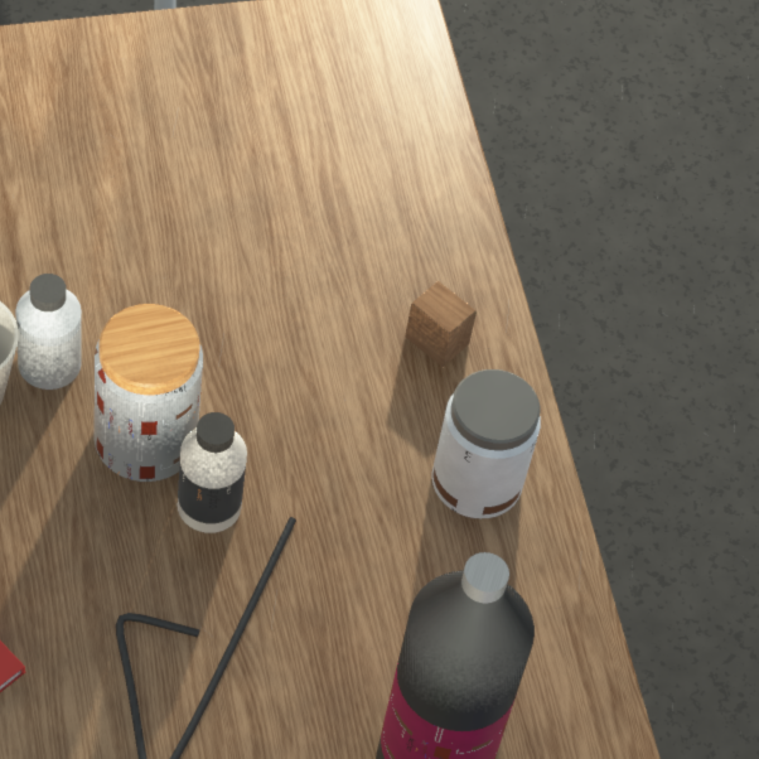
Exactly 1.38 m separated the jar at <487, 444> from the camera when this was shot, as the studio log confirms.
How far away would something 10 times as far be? 13.8 m
